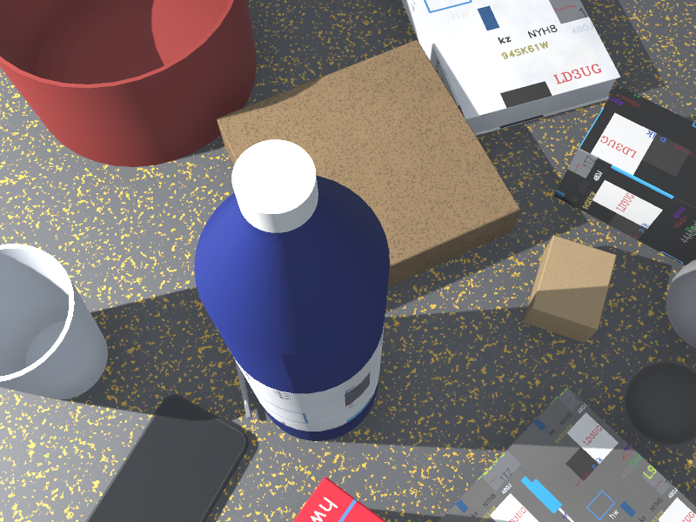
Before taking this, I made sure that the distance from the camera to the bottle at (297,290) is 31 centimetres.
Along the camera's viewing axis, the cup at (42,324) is 58 centimetres out.
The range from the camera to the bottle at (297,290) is 31 centimetres.
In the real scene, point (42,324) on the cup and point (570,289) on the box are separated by 39 centimetres, point to point.
